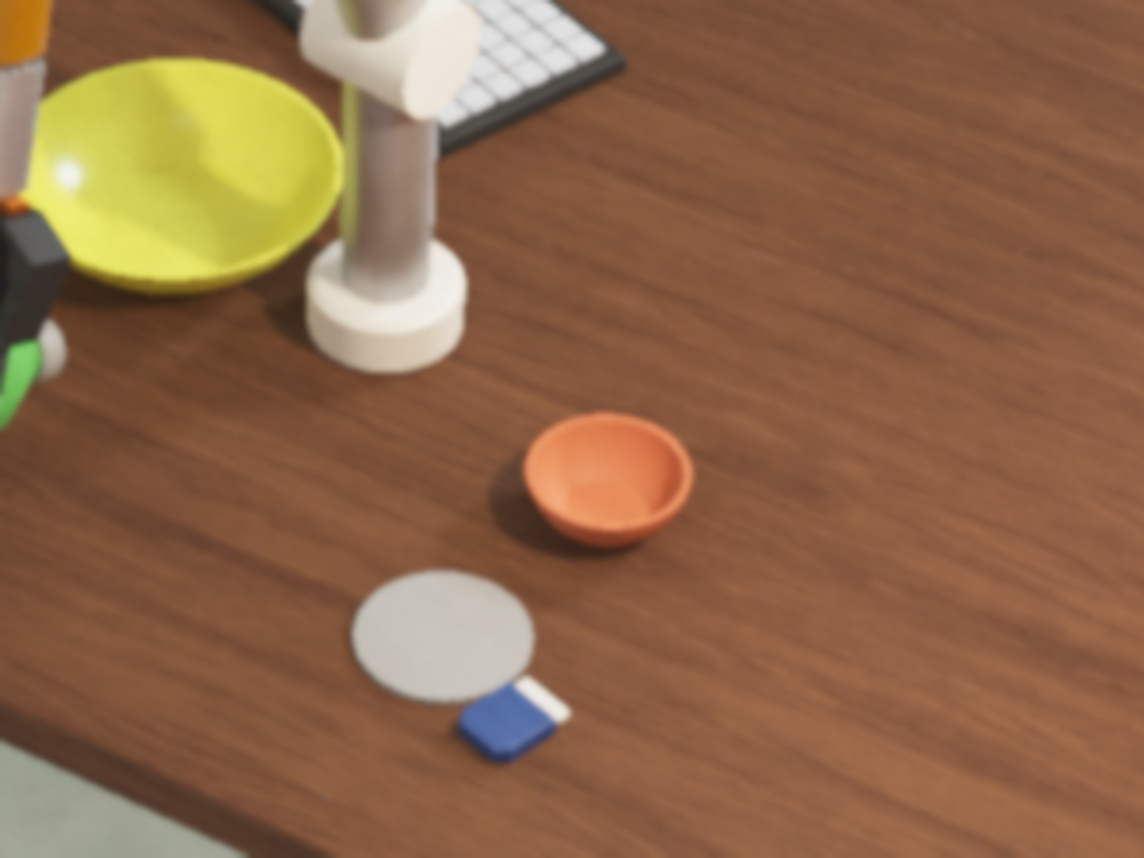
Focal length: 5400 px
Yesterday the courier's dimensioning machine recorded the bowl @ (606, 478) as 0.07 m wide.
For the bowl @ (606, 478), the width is 0.07 m.
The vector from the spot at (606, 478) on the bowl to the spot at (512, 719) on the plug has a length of 0.16 m.
